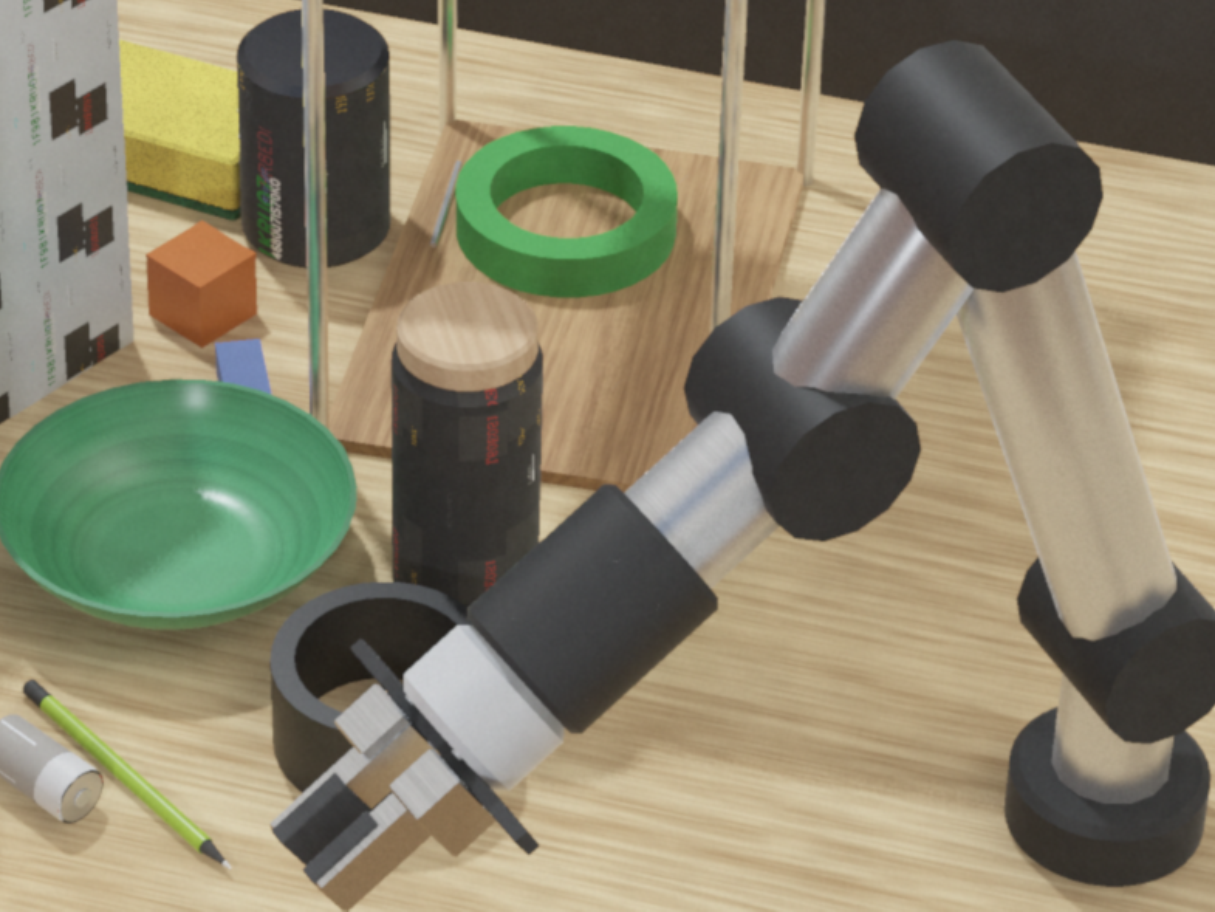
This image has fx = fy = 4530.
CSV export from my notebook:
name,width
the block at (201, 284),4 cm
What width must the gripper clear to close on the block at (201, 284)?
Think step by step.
Actual span = 4.0 cm (from the question)
So the width is 4.0 cm.
